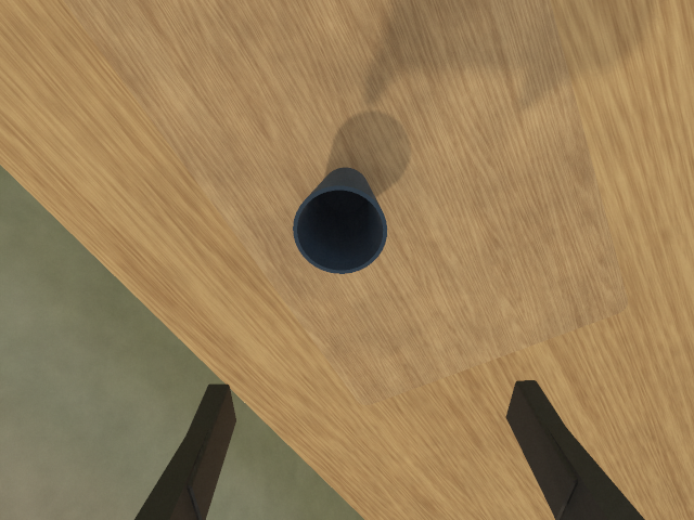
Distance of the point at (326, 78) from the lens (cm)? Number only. 31
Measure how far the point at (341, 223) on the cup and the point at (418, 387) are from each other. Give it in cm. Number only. 25.4
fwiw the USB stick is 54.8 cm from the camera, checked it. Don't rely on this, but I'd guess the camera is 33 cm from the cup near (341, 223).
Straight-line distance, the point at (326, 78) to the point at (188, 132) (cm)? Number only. 13.7
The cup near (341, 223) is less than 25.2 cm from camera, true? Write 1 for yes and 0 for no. 0
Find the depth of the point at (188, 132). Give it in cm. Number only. 33.3
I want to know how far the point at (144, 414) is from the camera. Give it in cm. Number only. 61
